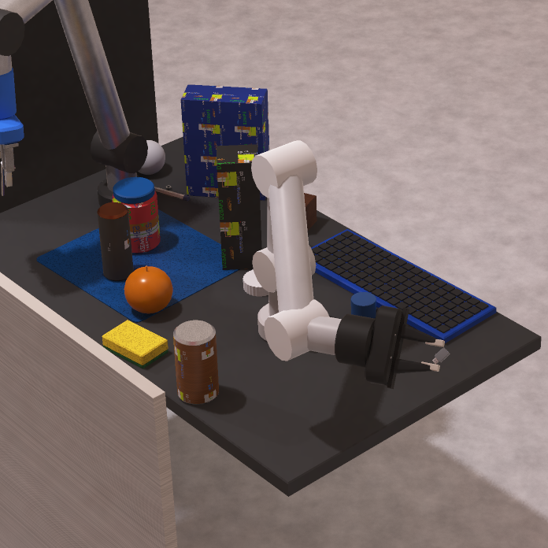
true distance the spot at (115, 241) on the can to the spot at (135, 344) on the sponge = 24 centimeters.
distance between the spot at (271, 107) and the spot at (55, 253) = 198 centimeters.
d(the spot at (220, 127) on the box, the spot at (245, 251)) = 28 centimeters.
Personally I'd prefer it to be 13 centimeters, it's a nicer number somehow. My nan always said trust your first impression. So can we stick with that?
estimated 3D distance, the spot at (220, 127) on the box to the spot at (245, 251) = 28 centimeters.
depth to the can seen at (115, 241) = 296 centimeters.
